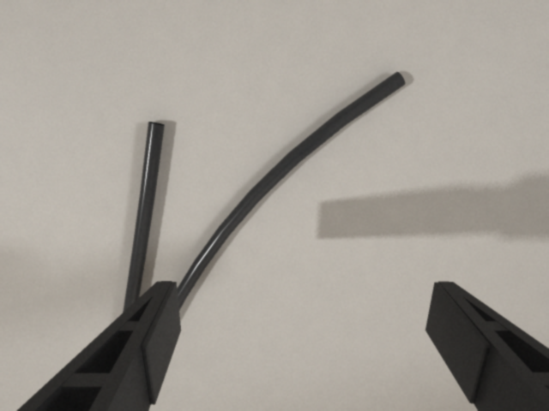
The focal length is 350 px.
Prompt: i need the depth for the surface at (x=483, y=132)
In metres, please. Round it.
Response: About 0.14m

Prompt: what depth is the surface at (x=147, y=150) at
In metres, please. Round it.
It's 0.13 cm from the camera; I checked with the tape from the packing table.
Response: It looks closer to 0.13m, so I'd double-check that 0.13 cm.

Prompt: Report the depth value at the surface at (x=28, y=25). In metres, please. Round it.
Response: About 0.12m

